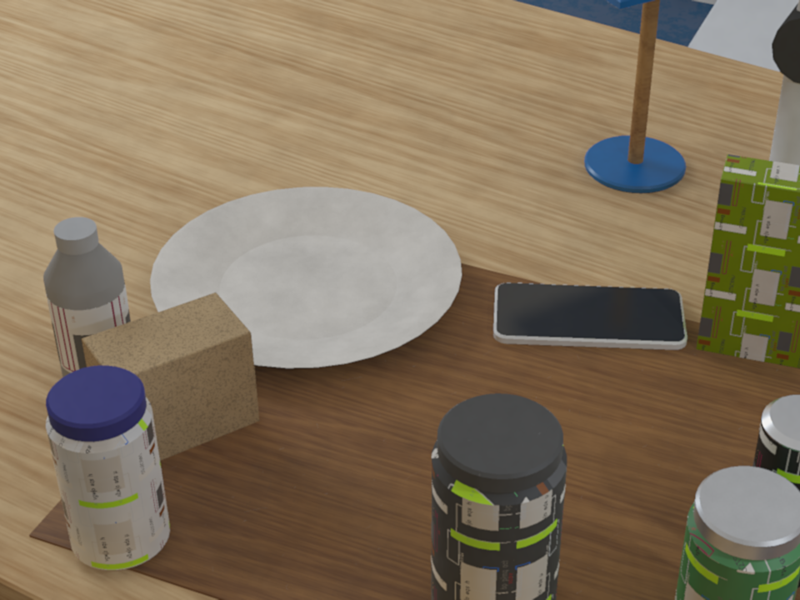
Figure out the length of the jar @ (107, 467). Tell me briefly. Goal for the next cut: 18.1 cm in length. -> Maybe 13.8 cm.
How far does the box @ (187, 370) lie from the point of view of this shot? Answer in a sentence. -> I'd estimate 100.9 cm.
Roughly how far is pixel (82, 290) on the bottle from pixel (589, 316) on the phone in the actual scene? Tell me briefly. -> Somewhere around 40 cm.
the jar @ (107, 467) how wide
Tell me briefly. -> 6.3 cm wide.
